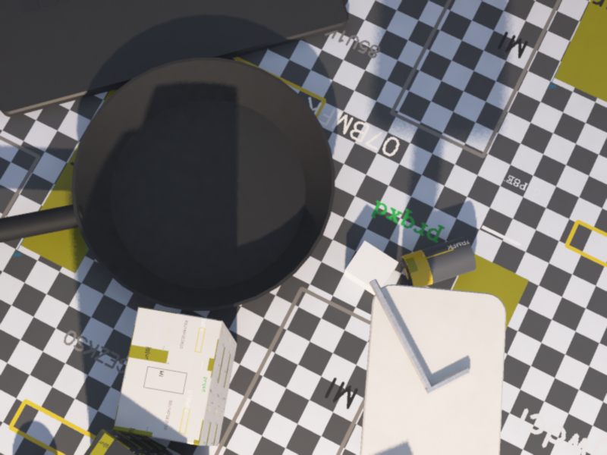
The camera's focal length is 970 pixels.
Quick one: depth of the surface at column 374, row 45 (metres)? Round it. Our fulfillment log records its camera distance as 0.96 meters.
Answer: 0.96 meters
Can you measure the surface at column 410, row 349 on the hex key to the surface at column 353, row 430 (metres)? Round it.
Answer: 0.26 meters
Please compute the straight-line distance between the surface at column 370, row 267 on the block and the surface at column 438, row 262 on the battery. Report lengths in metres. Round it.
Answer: 0.06 meters
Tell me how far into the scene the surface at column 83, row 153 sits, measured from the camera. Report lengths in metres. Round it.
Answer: 0.89 meters
